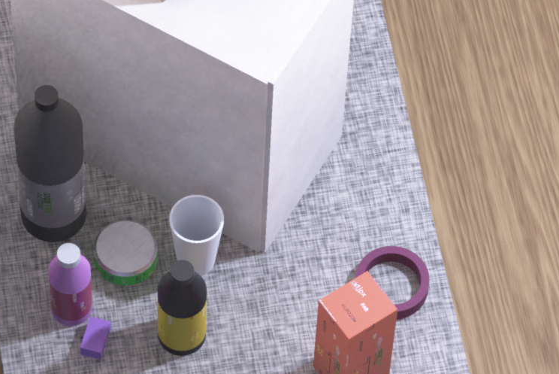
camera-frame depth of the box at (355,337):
4.3 m
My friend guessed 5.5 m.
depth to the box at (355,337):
4.3 m
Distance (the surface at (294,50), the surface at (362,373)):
0.5 m
